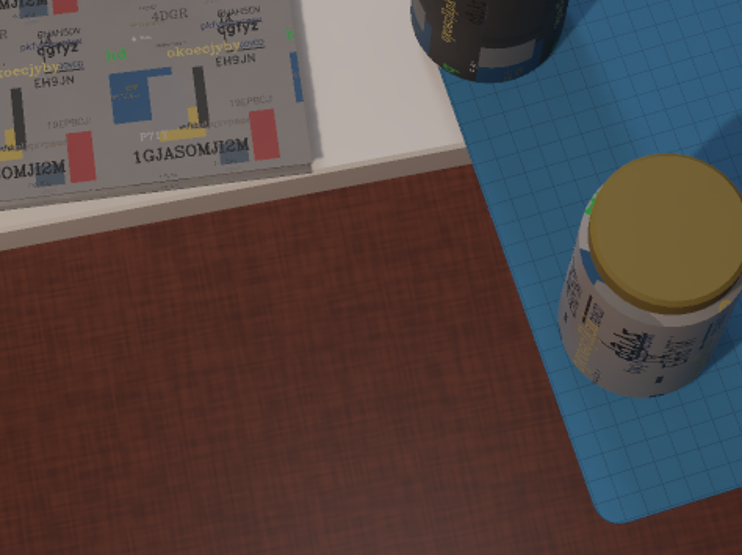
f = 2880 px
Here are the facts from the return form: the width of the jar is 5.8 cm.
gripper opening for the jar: 5.8 cm
